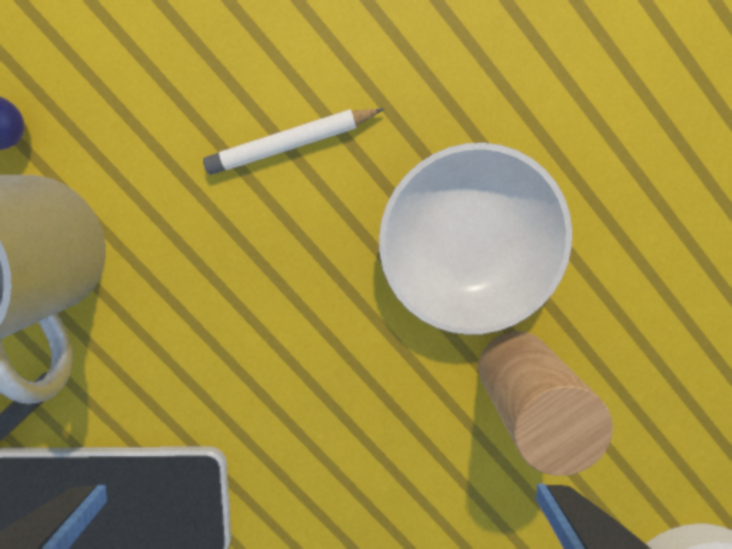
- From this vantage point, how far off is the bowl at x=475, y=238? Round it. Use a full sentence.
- The bowl at x=475, y=238 has a depth from the camera of 30 cm.
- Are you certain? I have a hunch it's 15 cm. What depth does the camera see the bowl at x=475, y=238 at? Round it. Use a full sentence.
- The distance between the lens and the bowl at x=475, y=238 is 30 cm.
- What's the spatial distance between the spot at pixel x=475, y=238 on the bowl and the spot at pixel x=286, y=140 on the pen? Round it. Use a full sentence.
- Going straight from the spot at pixel x=475, y=238 on the bowl to the spot at pixel x=286, y=140 on the pen covers 11 cm.
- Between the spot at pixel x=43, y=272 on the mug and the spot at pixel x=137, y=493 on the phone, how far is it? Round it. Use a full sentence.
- Measured in 3D, the distance from the spot at pixel x=137, y=493 on the phone to the spot at pixel x=43, y=272 on the mug is 15 cm.
